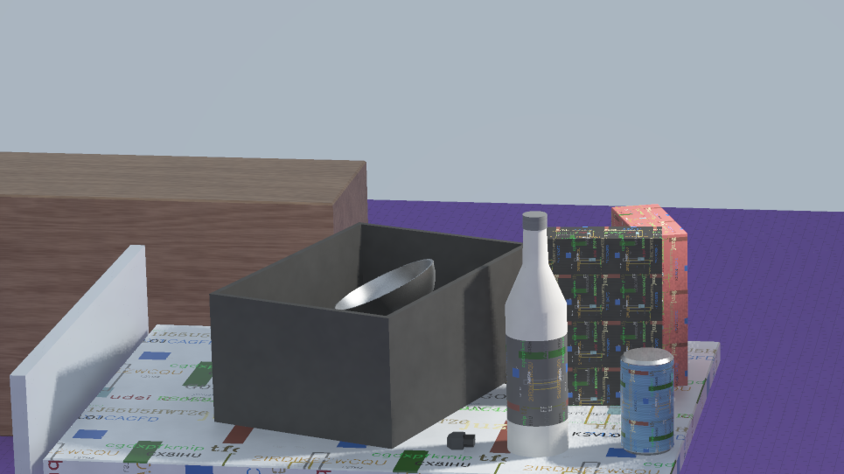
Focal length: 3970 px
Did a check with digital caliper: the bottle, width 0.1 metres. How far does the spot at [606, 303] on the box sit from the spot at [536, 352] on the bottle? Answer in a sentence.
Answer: I get 0.3 metres.
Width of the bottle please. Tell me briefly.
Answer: 0.1 metres wide.
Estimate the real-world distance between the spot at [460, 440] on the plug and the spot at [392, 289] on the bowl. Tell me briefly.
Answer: 0.48 metres
